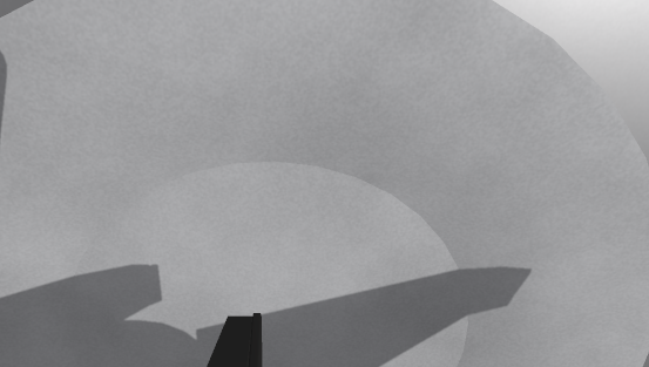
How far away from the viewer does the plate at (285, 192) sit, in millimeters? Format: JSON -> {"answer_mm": 110}
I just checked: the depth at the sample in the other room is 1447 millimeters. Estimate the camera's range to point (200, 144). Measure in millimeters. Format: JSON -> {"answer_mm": 101}
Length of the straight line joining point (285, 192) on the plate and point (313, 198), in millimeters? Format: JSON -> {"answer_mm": 7}
